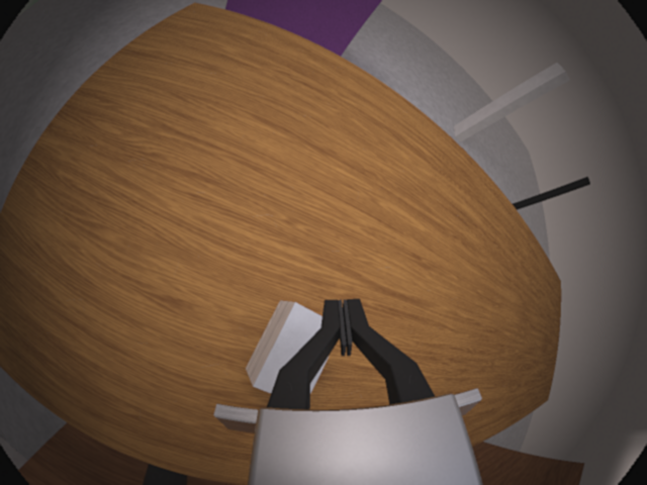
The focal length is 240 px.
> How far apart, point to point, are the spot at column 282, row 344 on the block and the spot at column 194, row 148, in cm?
21.4
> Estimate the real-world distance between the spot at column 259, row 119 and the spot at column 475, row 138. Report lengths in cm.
272.1
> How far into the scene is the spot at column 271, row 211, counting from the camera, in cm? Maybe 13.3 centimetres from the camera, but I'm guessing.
23.8
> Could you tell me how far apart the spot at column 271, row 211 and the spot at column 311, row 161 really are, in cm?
8.4
